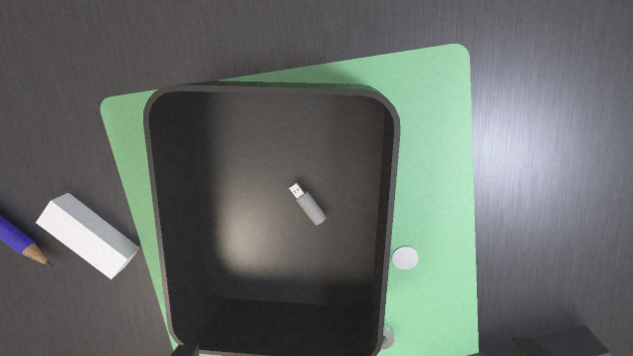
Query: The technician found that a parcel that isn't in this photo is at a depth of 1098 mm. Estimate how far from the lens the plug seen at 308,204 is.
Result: ~324 mm
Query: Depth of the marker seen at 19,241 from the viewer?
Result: ~366 mm
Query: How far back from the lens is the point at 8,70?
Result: ~330 mm
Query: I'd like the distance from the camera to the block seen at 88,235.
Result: ~346 mm
